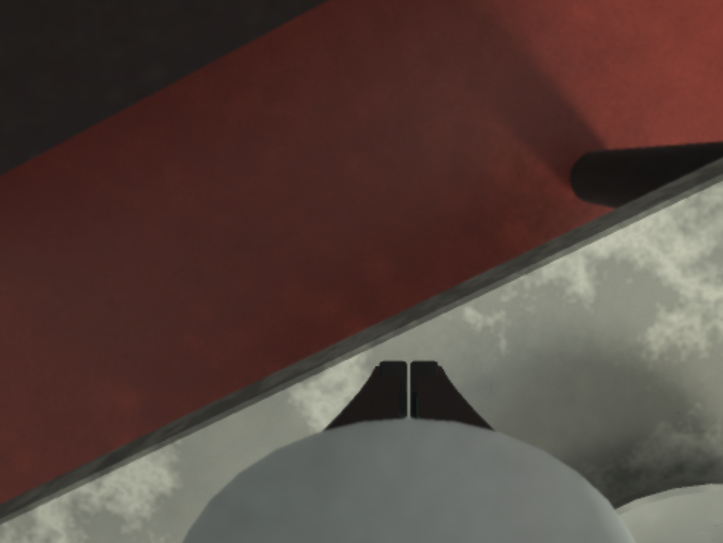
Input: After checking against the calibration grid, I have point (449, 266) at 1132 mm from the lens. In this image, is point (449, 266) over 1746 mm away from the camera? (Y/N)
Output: N
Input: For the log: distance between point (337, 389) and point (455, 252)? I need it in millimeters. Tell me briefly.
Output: The segment joining point (337, 389) and point (455, 252) has a length of 883 mm.
